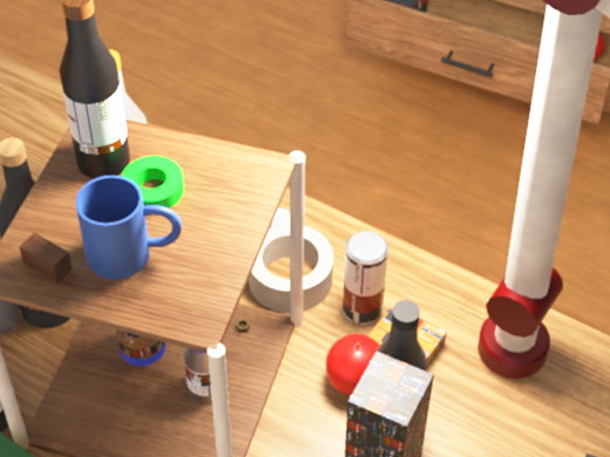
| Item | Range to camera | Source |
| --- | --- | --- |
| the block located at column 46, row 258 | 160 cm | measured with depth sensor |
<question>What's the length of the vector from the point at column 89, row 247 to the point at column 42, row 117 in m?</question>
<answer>Around 0.85 m</answer>
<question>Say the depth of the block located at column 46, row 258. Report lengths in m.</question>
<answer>1.6 m</answer>
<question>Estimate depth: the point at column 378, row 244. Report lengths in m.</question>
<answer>Around 1.96 m</answer>
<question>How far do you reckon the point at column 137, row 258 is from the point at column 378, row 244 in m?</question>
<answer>Around 0.48 m</answer>
